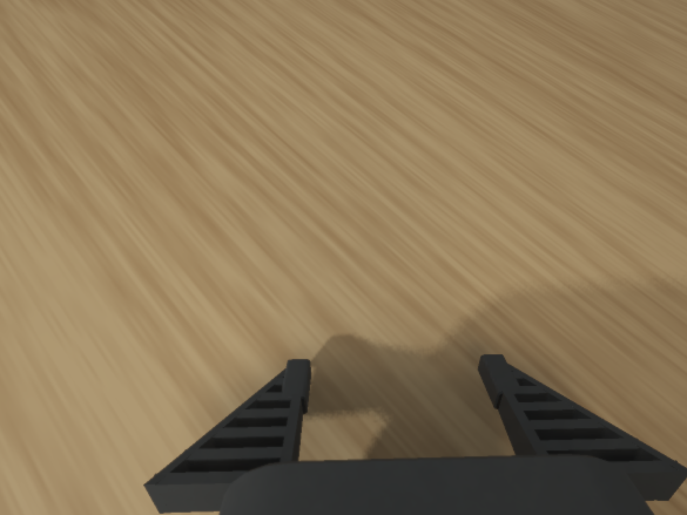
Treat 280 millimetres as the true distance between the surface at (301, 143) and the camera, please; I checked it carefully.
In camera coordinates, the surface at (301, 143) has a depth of 280 millimetres.
